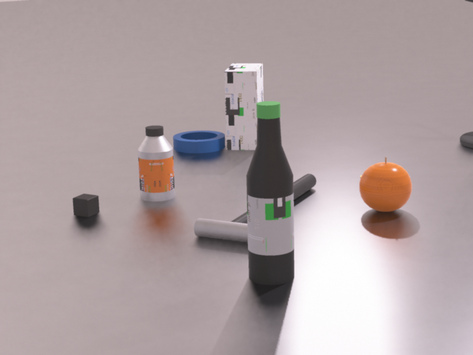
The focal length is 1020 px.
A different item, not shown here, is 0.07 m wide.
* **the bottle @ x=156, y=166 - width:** 0.06 m
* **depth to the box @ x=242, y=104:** 2.02 m
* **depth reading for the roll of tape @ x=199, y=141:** 2.03 m
